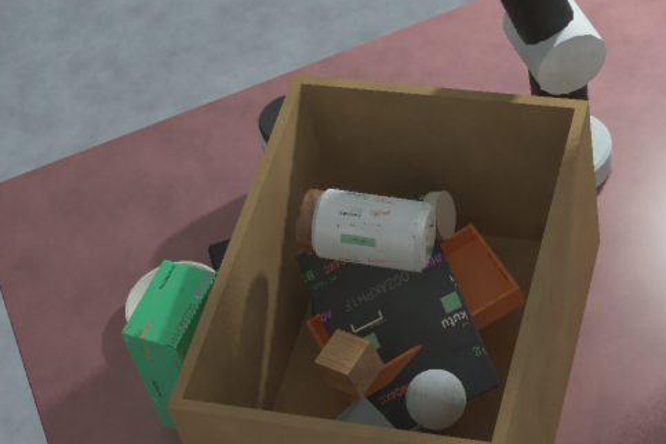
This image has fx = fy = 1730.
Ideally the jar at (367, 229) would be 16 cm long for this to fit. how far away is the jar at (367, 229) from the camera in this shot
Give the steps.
Physical span ≈ 13.1 cm
Opposite edges: (297, 219), (433, 238)
Span in the image = √((433 - 297)² + (238 - 219)²) = 137 px
Depth = focal length × physical span / span in the image = 1730 × 13.1 / 137 = 165.4 cm
